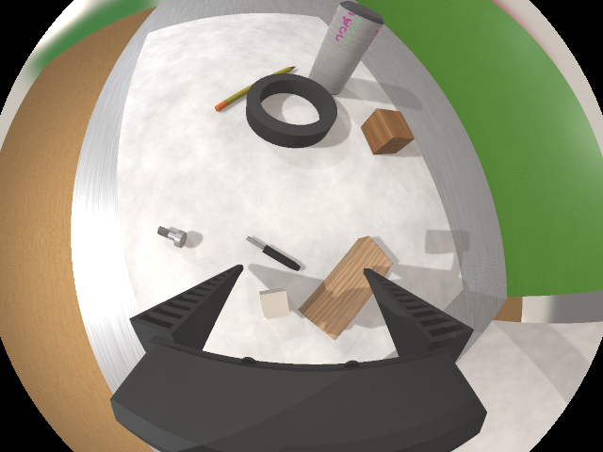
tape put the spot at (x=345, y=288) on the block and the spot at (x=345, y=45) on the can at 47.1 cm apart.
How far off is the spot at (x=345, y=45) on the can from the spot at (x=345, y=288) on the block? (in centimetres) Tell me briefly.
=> 47.1 cm, as you mentioned.
